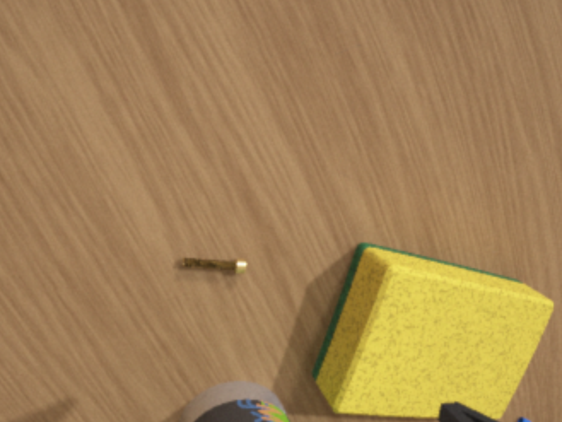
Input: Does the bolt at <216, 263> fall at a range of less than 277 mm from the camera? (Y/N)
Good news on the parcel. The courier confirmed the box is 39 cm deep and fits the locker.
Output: Y.
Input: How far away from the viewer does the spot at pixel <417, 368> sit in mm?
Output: 215 mm.
